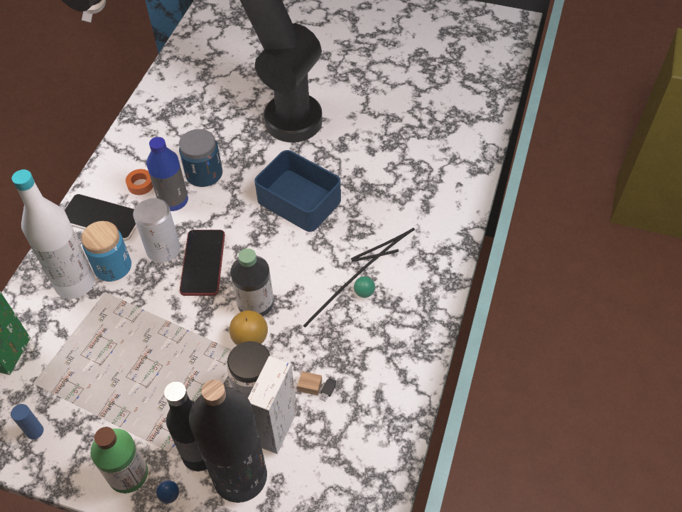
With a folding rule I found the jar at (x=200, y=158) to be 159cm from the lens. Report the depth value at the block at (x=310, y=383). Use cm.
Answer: Roughly 138cm.
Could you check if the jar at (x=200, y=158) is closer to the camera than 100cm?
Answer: No.
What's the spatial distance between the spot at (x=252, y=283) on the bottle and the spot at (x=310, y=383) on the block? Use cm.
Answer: Roughly 20cm.
